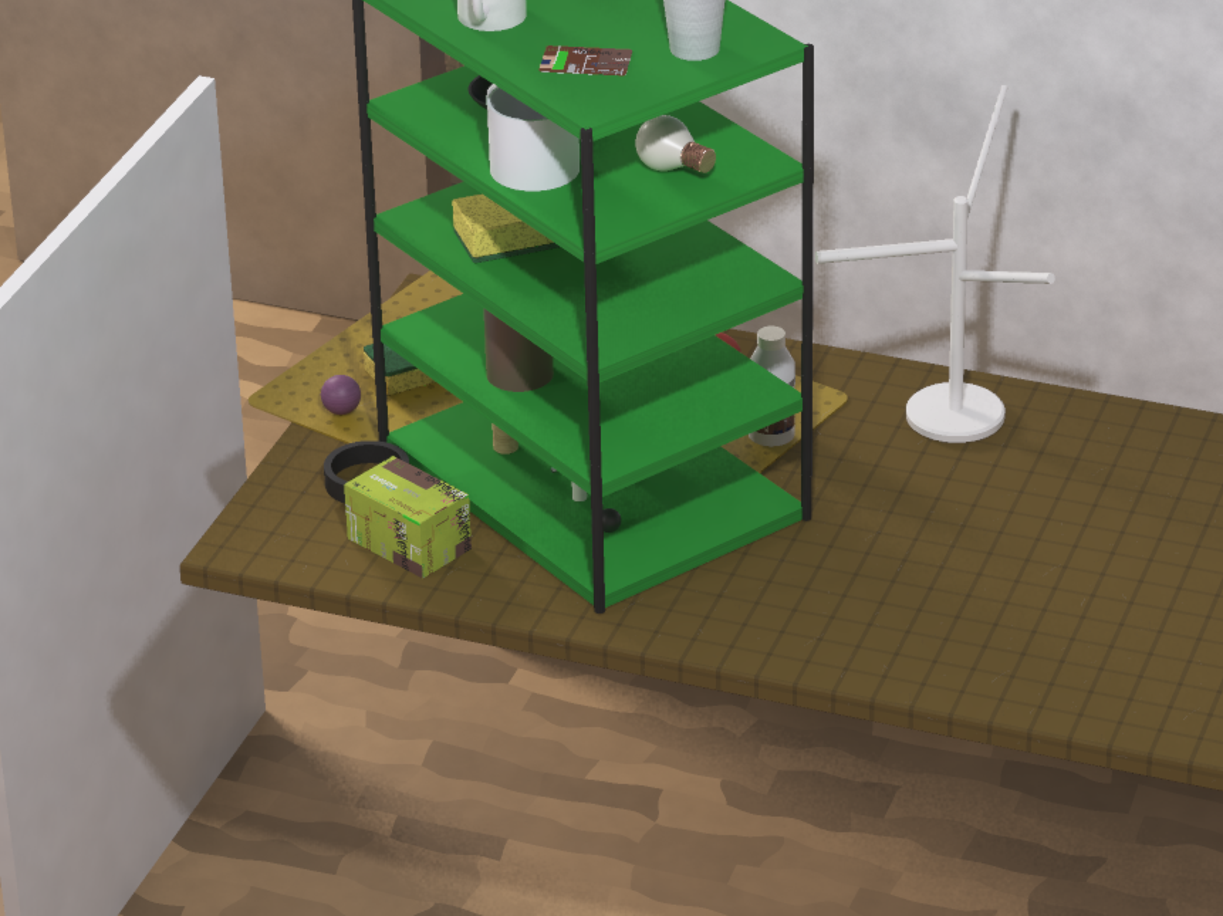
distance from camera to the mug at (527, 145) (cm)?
It's 420cm away.
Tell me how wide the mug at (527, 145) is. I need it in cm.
Roughly 10cm.
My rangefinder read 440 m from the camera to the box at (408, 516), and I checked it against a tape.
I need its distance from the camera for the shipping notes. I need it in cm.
It looks closer to 439cm, so I'd double-check that 440 m.
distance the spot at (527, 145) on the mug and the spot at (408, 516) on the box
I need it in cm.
Roughly 43cm in a straight line.
